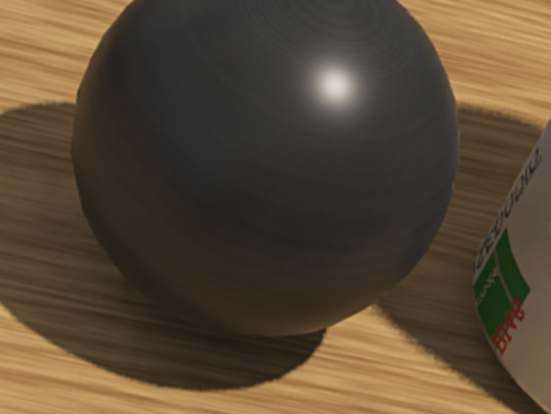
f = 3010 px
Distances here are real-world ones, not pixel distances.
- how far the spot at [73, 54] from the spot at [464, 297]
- I'd say 0.092 m.
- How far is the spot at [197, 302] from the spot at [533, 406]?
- ~0.08 m
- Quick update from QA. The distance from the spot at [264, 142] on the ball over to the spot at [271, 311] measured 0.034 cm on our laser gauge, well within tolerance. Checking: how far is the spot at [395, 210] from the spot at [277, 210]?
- About 0.022 m, straight-line.
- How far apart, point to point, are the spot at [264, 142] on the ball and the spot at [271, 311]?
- About 0.034 m, going by the photo. Is 0.034 cm a typo?
